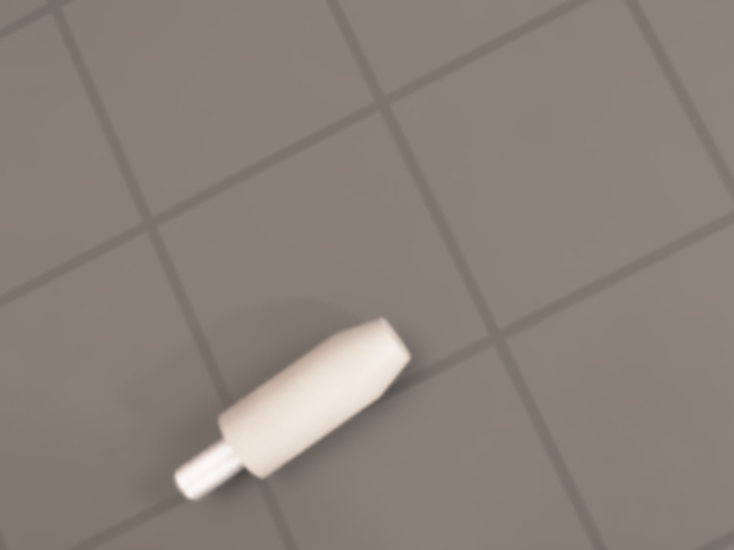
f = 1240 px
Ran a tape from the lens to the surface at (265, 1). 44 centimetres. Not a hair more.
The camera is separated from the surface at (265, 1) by 44 centimetres.
